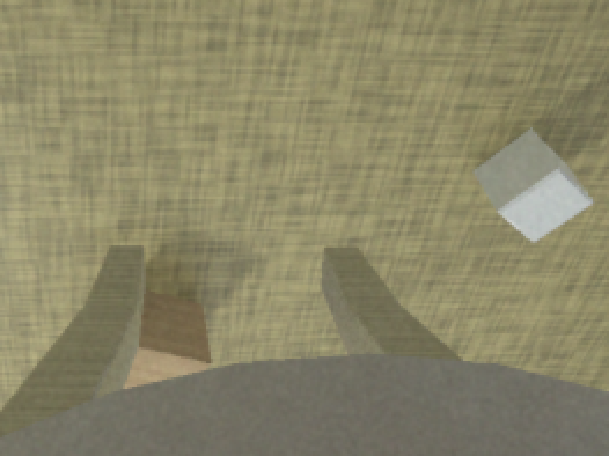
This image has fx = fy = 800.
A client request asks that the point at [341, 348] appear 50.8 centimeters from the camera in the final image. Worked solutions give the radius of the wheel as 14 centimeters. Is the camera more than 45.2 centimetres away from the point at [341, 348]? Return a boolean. false
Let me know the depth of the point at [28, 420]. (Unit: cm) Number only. 9.2
